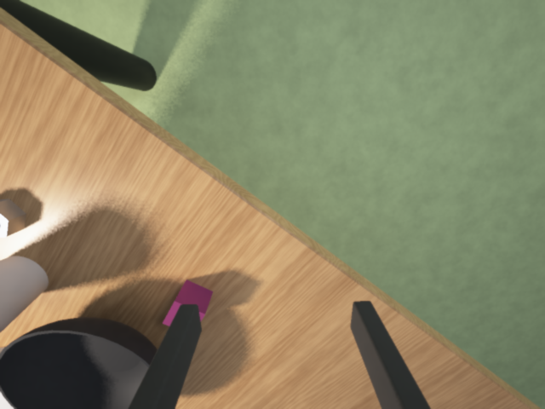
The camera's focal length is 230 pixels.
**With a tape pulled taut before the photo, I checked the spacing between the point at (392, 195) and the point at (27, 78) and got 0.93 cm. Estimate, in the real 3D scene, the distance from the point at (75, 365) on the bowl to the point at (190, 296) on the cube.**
0.2 m

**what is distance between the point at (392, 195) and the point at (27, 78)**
That 0.93 cm doesn't fit this picture. I'd estimate 0.928 m.

